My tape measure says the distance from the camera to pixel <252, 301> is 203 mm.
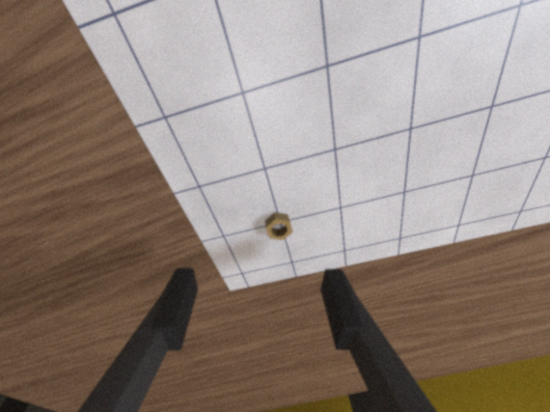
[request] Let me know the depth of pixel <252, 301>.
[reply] 203 mm
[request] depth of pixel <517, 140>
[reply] 140 mm
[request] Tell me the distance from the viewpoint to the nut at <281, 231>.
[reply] 156 mm
